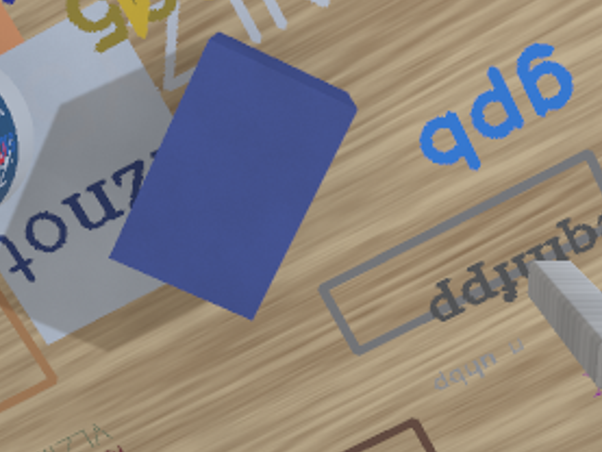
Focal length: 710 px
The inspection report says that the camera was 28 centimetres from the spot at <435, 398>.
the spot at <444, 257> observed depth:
26 centimetres
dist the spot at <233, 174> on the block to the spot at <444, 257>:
9 centimetres
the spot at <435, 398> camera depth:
28 centimetres
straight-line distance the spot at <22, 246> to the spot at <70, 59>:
7 centimetres
